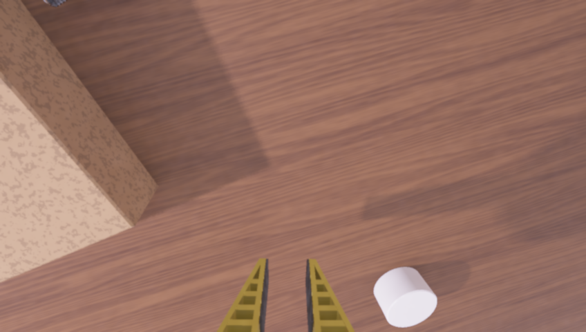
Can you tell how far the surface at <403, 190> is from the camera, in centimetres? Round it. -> 17
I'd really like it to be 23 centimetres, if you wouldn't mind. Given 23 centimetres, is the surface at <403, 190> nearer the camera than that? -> Yes
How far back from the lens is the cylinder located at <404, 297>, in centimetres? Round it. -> 18
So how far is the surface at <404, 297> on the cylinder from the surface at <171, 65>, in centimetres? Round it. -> 19
